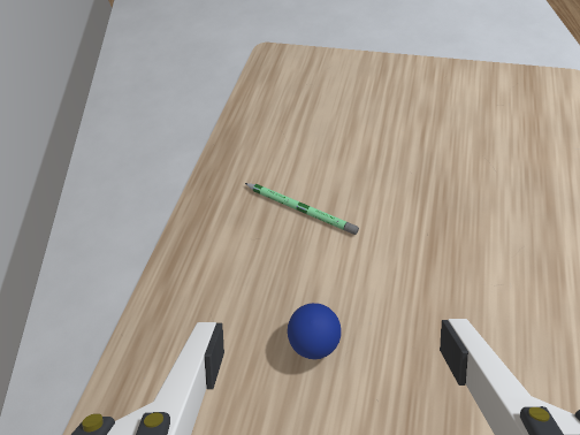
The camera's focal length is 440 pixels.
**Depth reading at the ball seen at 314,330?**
306 mm.

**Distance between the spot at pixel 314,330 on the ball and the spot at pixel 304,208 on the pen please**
126 mm.

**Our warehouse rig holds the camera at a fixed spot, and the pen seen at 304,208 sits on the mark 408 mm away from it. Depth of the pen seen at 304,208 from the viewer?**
408 mm.

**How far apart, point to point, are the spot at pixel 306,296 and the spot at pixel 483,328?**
142 mm.

